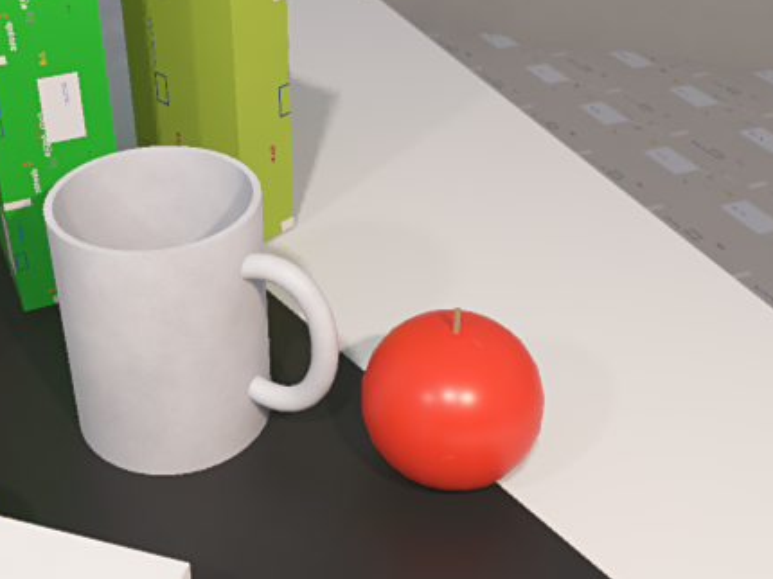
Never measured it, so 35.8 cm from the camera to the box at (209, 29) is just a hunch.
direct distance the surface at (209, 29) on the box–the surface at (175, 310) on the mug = 17.3 cm
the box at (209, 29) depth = 49.5 cm
